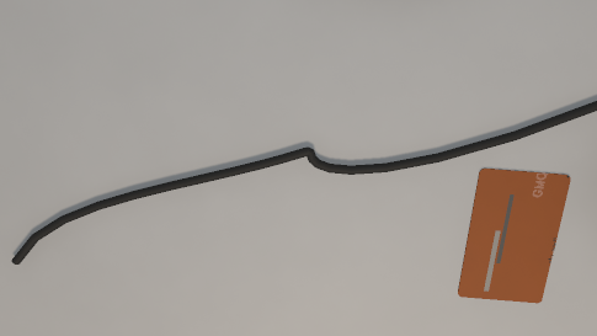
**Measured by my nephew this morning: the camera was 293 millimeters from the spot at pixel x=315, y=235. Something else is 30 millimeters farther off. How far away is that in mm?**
323 millimeters.

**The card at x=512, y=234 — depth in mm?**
About 287 millimeters.

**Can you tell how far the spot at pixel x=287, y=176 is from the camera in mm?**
About 283 millimeters.

